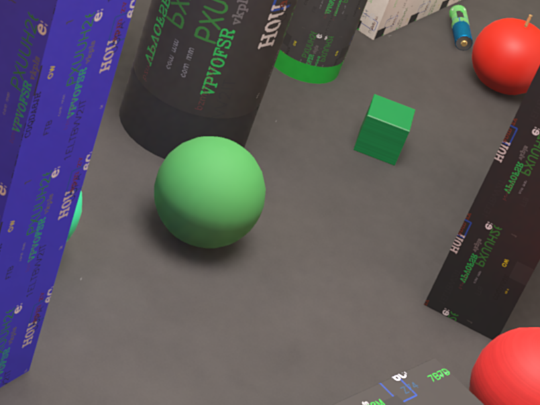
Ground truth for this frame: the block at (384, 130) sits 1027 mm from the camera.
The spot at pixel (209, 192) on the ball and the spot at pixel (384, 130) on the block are 209 mm apart.
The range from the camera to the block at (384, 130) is 1027 mm.
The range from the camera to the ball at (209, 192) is 861 mm.
